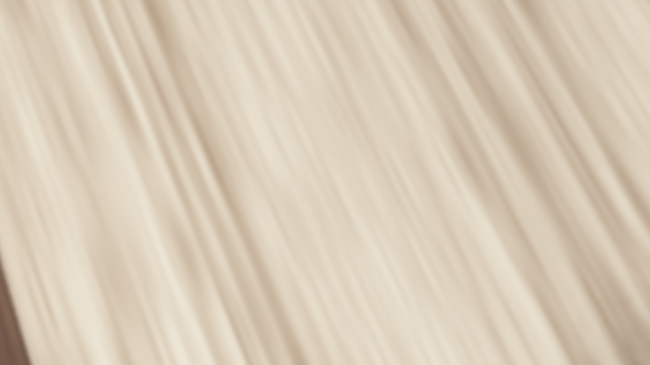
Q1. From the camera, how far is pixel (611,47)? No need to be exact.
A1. 0.32 m

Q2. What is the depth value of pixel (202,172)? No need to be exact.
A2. 0.29 m

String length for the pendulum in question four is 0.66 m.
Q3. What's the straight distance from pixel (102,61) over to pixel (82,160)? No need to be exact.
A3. 0.03 m

